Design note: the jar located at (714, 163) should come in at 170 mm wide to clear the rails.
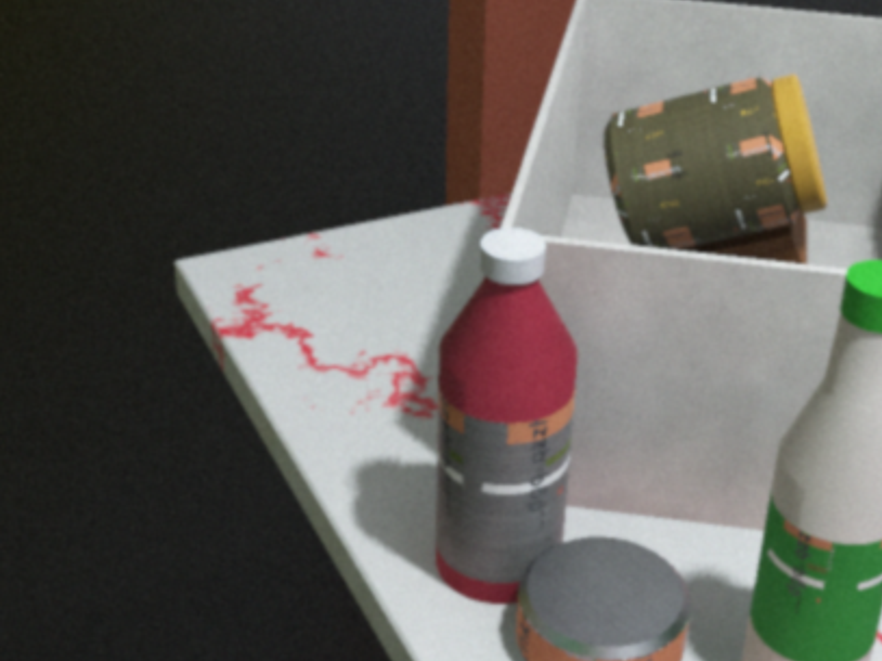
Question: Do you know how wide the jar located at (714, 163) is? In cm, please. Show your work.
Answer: Distance ≈ 76.1 cm
Edges: (611, 190), (813, 140)
Size in pixels = √((813 − 611)² + (190 − 140)²) = 208 px
Focal length ≈ 1400 px
Actual size = distance × size in pixels ÷ focal length = 76.1 × 208 ÷ 1400 = 11.3 cm
